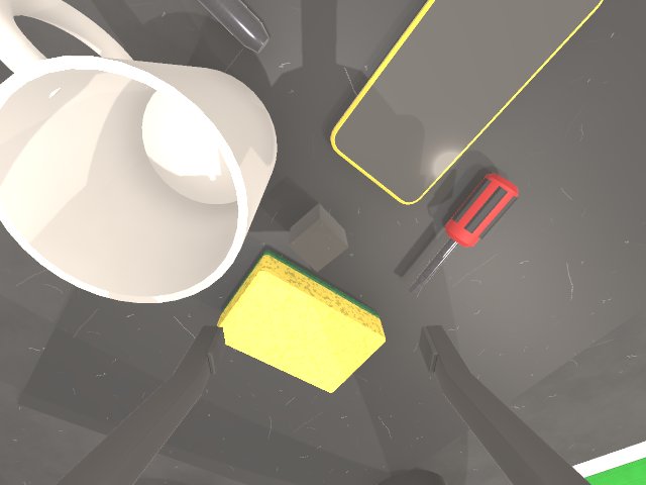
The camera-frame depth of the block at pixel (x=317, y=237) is 19 centimeters.
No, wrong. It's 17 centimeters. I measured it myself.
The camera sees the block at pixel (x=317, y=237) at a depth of 17 centimeters.
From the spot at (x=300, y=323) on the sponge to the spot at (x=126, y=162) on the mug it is 12 centimeters.
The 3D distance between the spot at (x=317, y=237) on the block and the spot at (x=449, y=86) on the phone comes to 10 centimeters.
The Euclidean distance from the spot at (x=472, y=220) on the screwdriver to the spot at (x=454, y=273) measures 5 centimeters.
